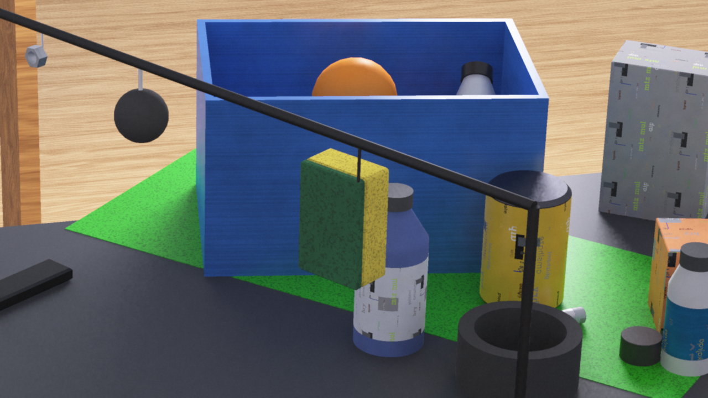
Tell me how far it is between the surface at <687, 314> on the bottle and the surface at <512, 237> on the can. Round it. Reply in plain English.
17 centimeters or so.
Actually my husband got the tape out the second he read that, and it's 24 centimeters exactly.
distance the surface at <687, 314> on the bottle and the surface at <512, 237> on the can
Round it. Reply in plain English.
Straight line: 24 centimeters.
